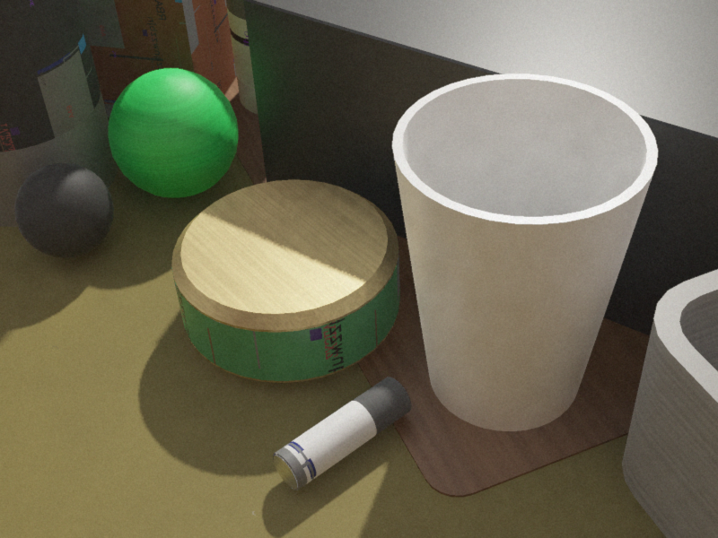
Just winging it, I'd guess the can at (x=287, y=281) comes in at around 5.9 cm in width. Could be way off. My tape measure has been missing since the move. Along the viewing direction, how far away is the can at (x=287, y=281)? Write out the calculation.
Real size ≈ 8.1 cm
Edge pixels: (178, 298), (398, 264)
Size in the image = √((398 - 178)² + (298 - 264)²) = 223 px
Focal length ≈ 990 px
Distance = focal length × real size / size in the image = 990 × 8.1 / 223 = 36.0 cm
